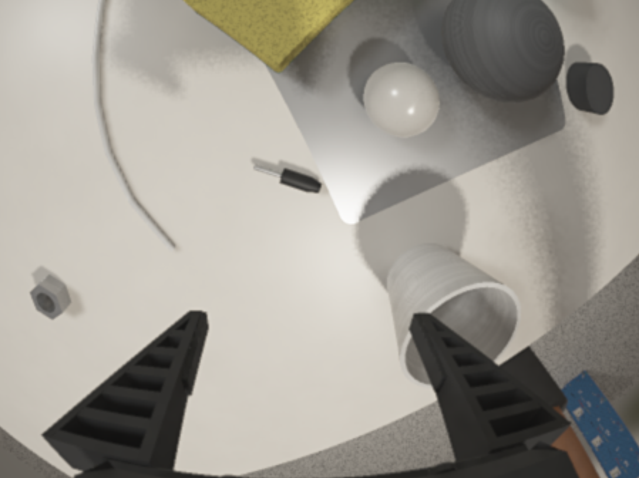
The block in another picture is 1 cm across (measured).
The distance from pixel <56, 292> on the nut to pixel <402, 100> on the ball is 28 cm.
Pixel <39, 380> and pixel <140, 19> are 39.2 cm apart.
